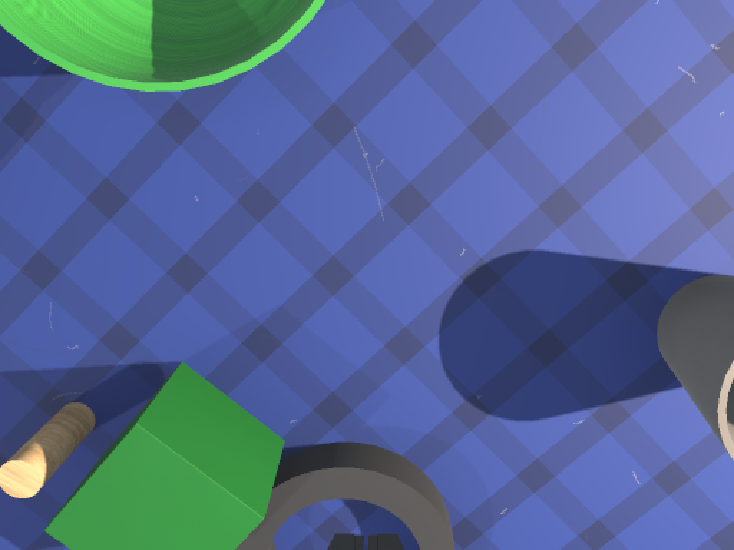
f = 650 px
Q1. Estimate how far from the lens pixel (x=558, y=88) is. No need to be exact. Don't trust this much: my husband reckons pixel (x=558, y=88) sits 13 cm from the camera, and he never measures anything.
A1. around 28 cm

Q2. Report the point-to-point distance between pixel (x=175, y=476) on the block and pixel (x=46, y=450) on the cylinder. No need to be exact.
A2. around 7 cm

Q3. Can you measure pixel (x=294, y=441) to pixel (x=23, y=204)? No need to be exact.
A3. around 17 cm

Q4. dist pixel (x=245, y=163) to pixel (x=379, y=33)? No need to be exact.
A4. around 8 cm

